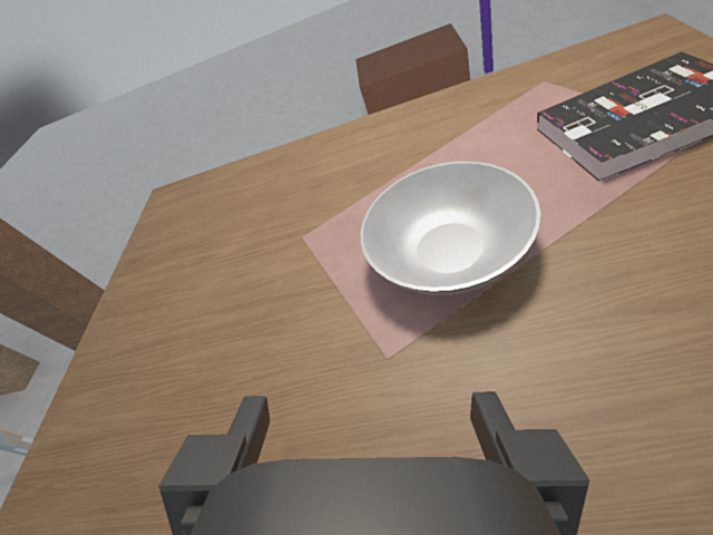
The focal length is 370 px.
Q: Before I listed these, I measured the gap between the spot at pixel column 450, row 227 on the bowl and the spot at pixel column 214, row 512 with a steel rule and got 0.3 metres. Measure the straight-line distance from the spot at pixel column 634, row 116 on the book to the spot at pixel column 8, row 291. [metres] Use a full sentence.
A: Taking depth into account, the spot at pixel column 634, row 116 on the book and the spot at pixel column 8, row 291 are 1.289 metres apart.
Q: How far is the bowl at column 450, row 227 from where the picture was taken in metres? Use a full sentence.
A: Relative to the camera, the bowl at column 450, row 227 sits at a depth of 0.335 metres.
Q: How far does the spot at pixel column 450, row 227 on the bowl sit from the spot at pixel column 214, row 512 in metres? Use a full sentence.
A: Measured in 3D, the distance from the spot at pixel column 450, row 227 on the bowl to the spot at pixel column 214, row 512 is 0.3 metres.
